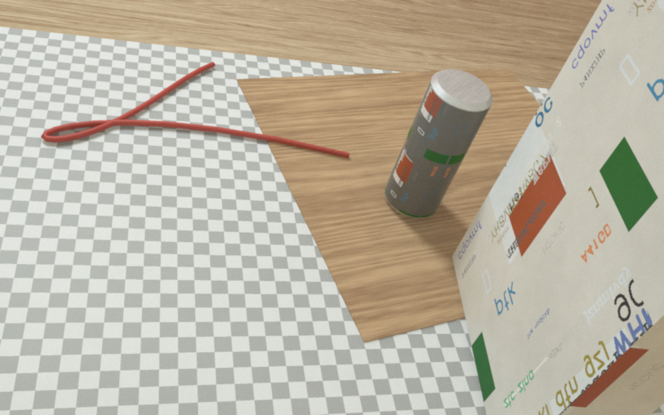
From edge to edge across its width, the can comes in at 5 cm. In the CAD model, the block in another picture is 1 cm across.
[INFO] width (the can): 5 cm
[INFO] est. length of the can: 13 cm
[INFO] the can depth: 51 cm
